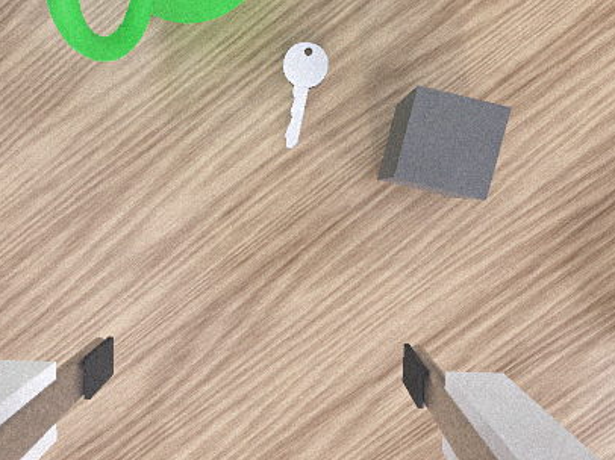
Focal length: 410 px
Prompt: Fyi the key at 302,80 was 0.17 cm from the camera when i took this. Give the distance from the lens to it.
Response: About 19.7 cm, going by the photo. Is 0.17 cm a typo?

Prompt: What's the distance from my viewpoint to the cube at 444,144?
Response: Roughly 16.7 cm.

